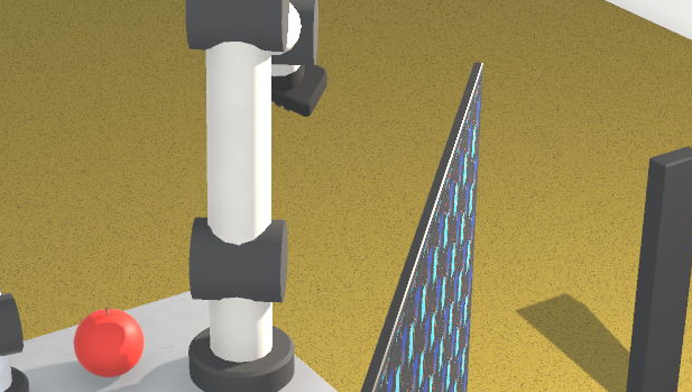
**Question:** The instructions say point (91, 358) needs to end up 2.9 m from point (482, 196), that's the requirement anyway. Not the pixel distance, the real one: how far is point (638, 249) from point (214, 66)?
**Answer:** Looks like 2.53 m.

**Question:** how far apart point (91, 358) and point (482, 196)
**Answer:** They're about 2.6 m apart.

